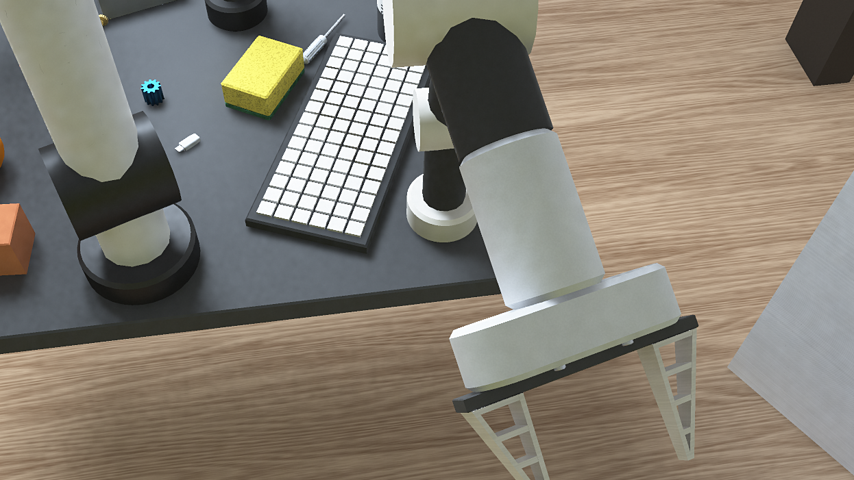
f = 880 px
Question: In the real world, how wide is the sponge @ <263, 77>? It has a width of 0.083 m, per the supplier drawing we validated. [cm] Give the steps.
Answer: Actual size = 8.3 cm, as given
No estimate is needed, so the answer is 8.3 cm.
